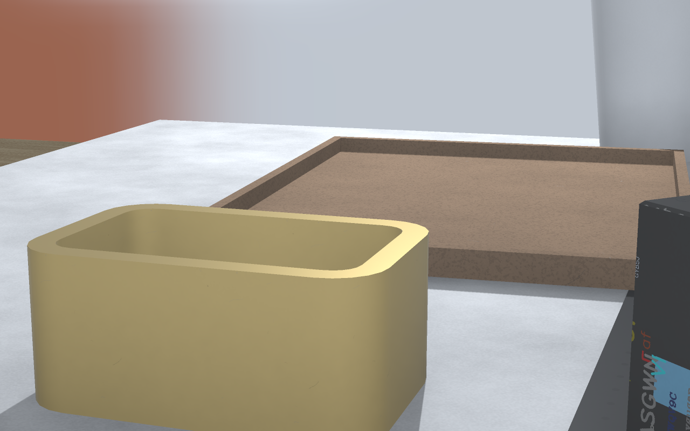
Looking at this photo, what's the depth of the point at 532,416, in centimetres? 30.2 cm
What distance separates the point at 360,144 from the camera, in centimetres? 68.2 cm
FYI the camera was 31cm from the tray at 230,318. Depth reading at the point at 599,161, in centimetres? 71.3 cm
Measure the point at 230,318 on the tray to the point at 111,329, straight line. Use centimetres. 3.6 cm
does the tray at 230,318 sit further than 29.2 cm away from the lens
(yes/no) Yes
